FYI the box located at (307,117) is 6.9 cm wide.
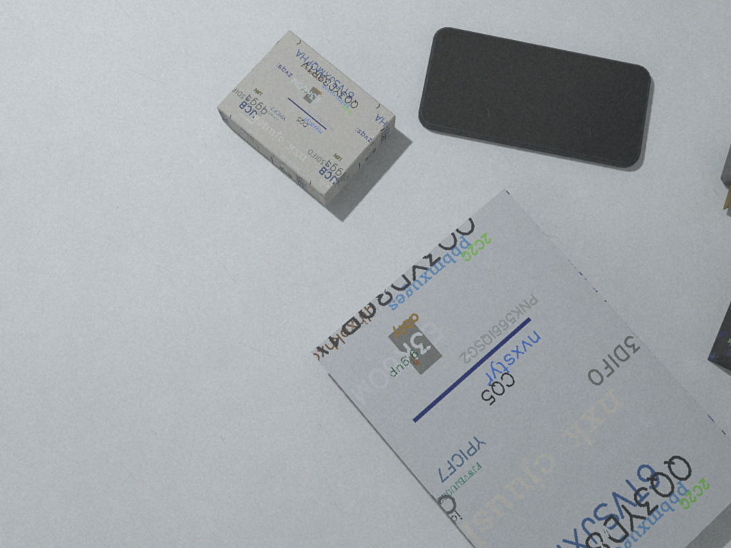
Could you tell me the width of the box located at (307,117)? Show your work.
Actual size = 6.9 cm (given)
So the width is 6.9 cm.
